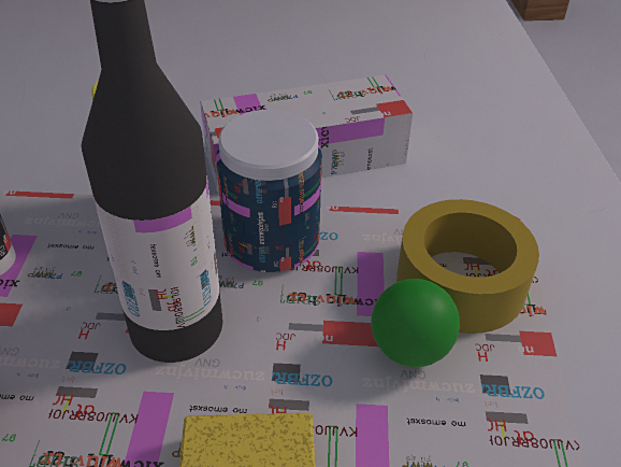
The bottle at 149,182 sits 42.2 cm from the camera.
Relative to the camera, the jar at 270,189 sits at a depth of 54.4 cm.
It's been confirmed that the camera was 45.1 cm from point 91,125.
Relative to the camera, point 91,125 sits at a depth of 45.1 cm.
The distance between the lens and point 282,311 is 63 cm.
